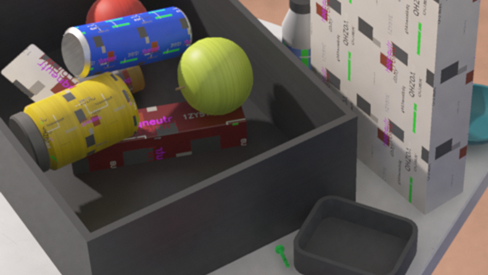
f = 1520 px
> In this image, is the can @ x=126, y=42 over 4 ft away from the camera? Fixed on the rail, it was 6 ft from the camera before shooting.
Yep.
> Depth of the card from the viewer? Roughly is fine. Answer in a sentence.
The camera is 6 ft from the card.
